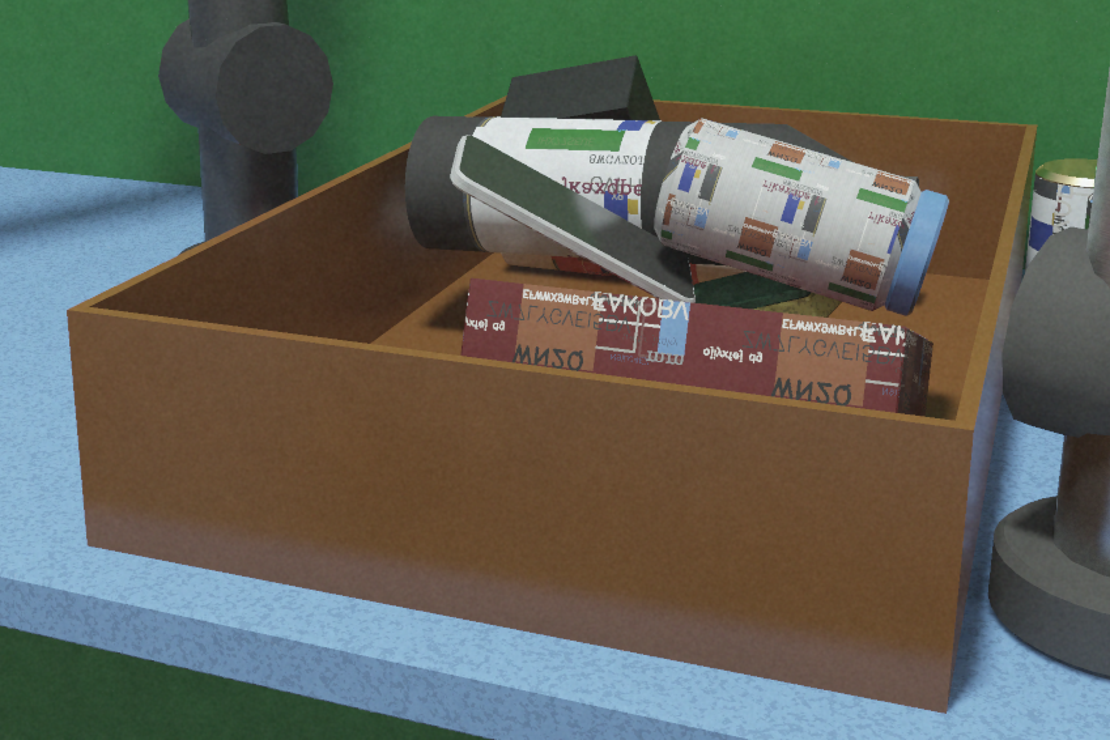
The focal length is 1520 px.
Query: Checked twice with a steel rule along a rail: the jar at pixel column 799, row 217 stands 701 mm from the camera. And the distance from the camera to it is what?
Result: 701 mm
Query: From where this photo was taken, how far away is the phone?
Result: approximately 731 mm
